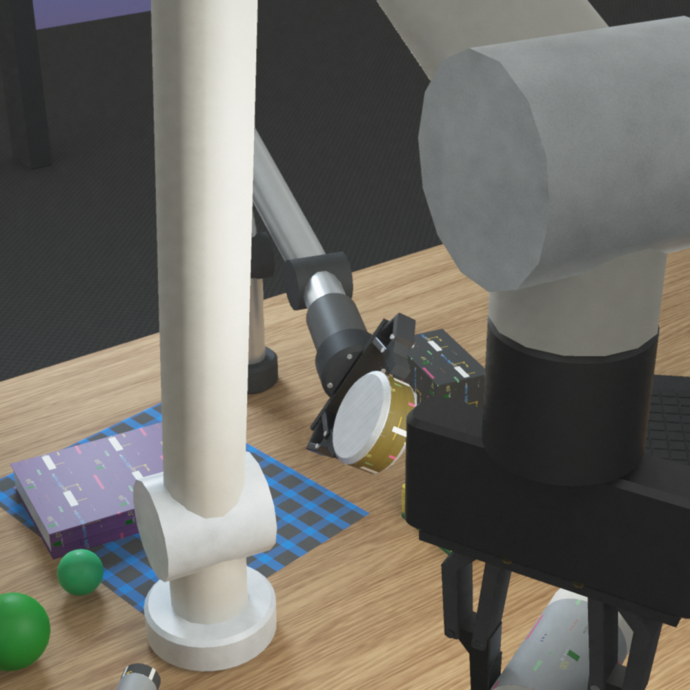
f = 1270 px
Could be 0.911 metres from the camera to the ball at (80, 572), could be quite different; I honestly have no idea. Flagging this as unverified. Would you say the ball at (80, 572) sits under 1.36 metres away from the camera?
Yep
